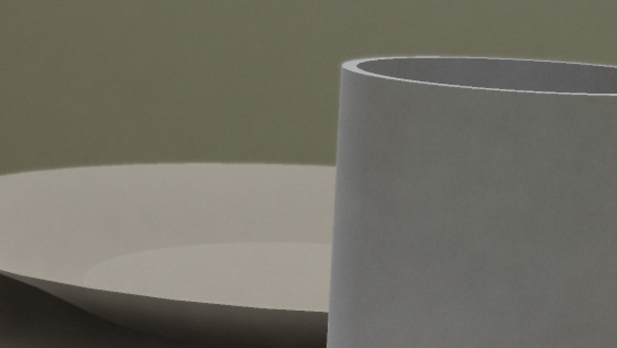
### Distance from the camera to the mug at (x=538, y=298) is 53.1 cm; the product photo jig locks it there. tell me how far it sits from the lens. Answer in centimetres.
53.1

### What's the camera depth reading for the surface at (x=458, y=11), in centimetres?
437

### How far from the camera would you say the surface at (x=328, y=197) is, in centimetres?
101

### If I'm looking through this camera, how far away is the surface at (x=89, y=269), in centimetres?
87.8

